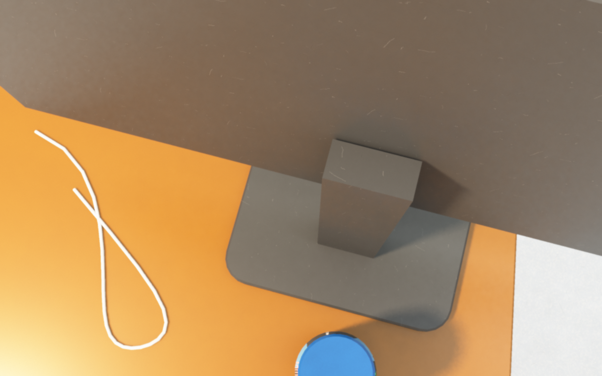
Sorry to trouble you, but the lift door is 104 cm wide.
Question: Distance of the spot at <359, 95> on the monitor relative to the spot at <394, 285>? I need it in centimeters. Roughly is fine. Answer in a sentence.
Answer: The straight-line distance between the spot at <359, 95> on the monitor and the spot at <394, 285> is 36 cm.

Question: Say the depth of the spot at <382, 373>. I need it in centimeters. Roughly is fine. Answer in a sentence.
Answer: The z-distance from the camera to the spot at <382, 373> is 68 cm.

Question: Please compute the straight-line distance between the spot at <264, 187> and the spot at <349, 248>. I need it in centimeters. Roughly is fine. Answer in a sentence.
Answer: A string stretched from the spot at <264, 187> to the spot at <349, 248> would measure 10 cm.

